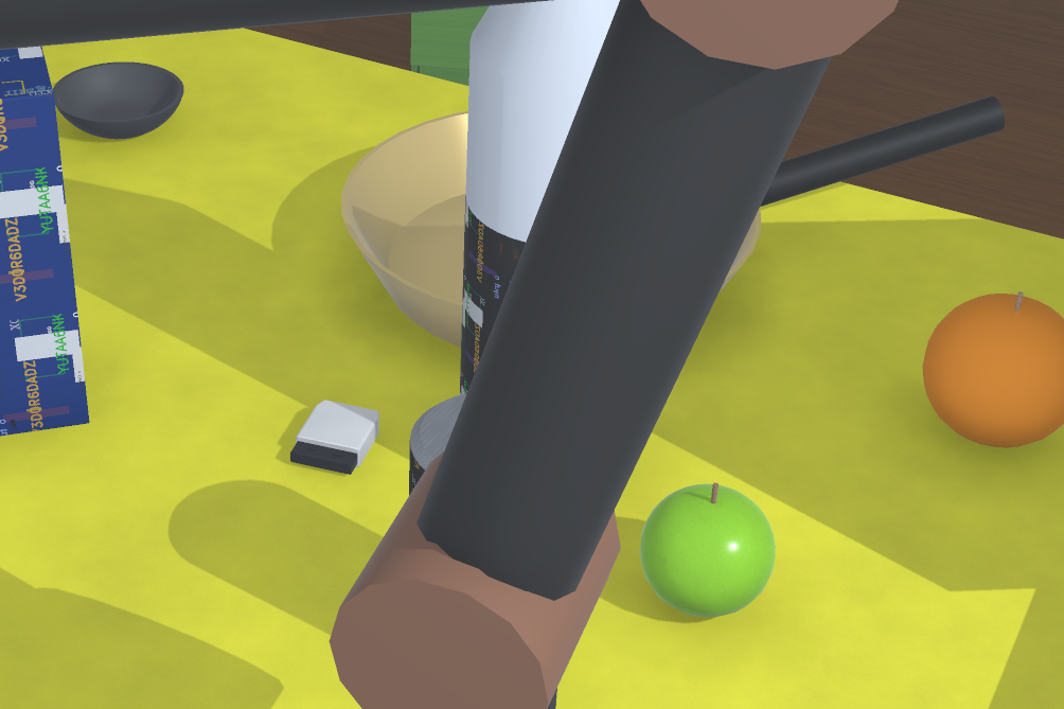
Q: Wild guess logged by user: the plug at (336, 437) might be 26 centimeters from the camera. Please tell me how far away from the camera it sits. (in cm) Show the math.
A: Real span ~ 3.7 cm
Endpoints: (301, 429), (371, 444)
Span in the image = sqrt((371 - 301)**2 + (444 - 429)**2) = 72 px
Focal length ~ 1950 px
Depth = focal length * real span / span in the image = 1950 * 3.7 / 72 = 100.2 cm
